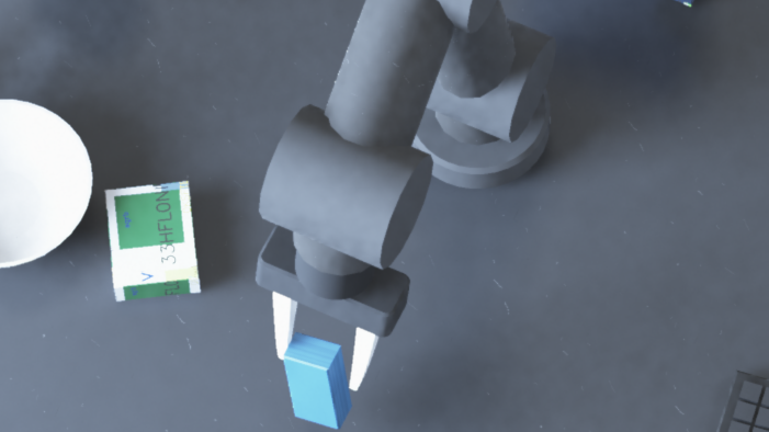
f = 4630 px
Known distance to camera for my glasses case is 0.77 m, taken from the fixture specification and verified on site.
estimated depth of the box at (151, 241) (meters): 3.92
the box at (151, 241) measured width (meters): 0.07
